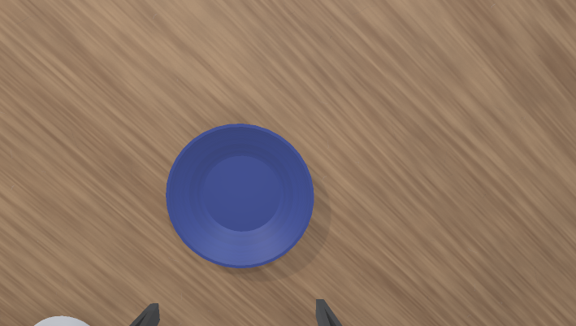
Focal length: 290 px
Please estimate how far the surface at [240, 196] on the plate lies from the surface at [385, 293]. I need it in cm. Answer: 19
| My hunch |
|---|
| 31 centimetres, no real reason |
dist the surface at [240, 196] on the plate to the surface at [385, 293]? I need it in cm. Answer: 19
